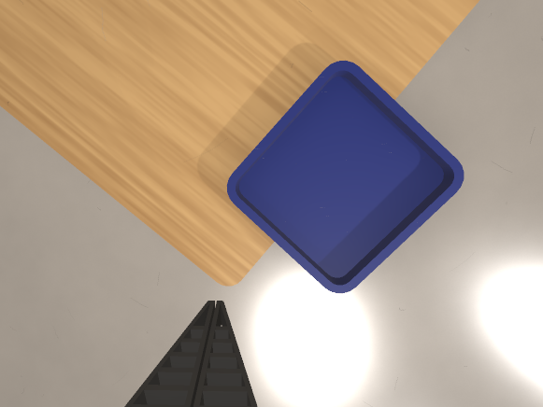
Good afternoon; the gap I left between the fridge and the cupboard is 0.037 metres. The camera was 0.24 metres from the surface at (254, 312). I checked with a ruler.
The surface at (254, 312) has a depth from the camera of 0.24 metres.
